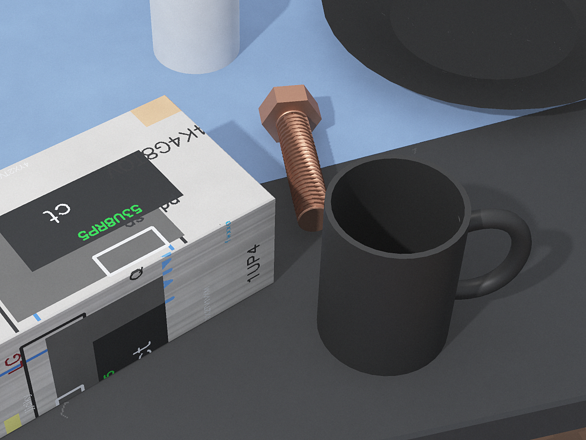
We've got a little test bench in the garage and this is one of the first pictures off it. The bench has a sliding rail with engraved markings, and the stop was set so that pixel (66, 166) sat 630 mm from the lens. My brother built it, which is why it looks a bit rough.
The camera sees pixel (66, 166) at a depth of 630 mm.
